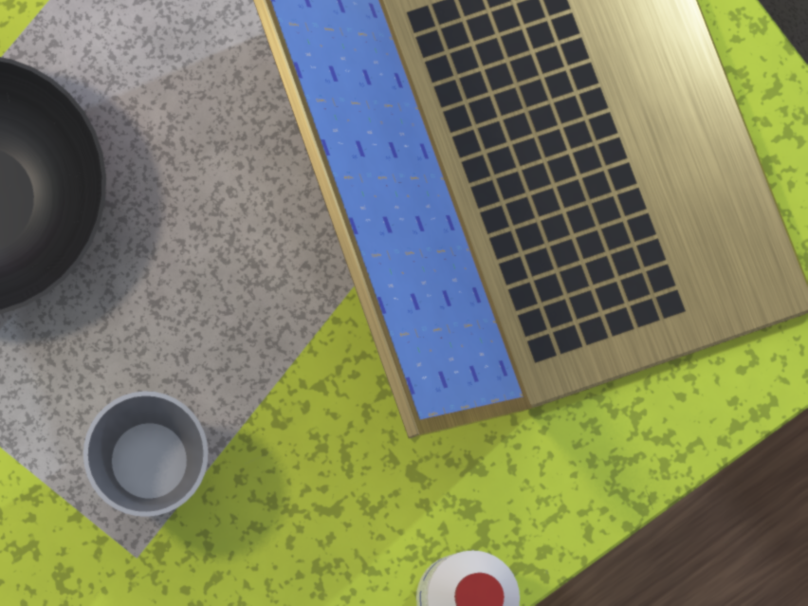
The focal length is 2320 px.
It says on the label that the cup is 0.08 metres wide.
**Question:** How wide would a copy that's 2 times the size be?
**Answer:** 0.16 metres

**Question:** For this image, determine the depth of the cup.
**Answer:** 1.57 metres

